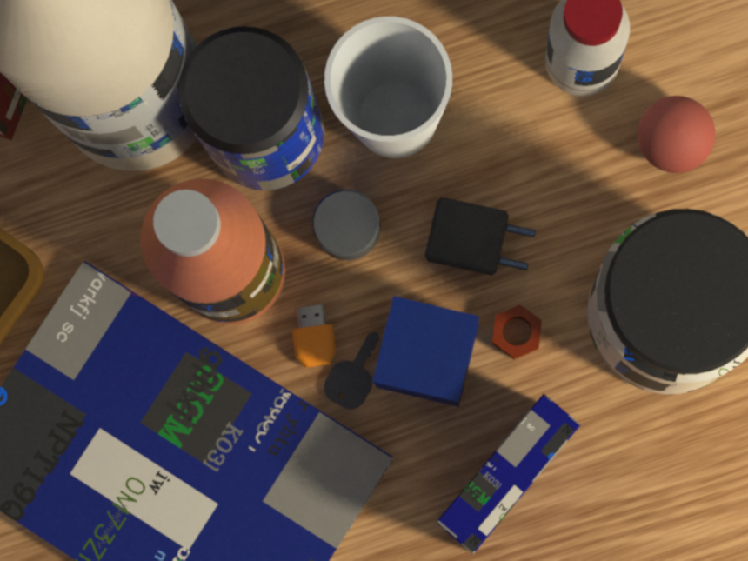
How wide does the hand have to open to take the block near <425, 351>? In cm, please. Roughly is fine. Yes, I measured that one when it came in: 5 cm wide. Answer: 5 cm
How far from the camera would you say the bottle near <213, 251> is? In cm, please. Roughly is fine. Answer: About 105 cm
